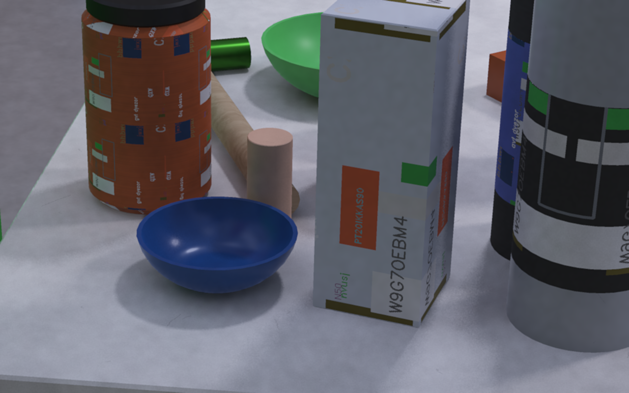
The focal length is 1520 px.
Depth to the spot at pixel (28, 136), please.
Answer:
About 310.9 centimeters
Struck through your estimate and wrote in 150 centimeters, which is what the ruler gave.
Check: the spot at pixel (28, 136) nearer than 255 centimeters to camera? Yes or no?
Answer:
Yes
